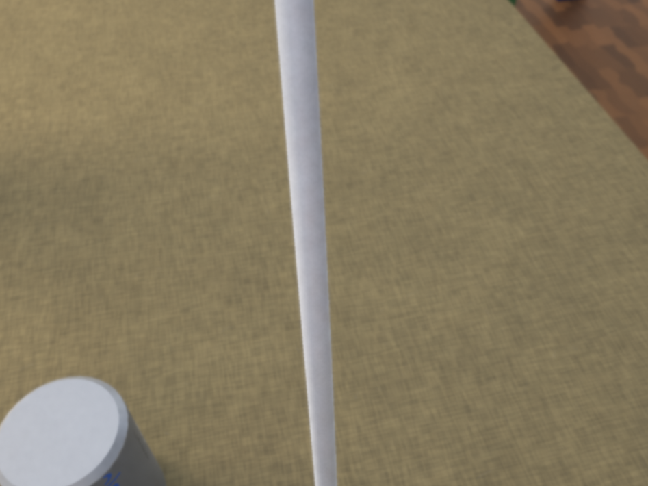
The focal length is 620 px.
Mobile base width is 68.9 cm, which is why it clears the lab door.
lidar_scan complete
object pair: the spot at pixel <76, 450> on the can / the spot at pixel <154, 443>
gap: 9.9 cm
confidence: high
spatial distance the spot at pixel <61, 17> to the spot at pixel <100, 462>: 60.4 cm.
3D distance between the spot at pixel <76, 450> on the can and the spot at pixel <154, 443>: 9.9 cm.
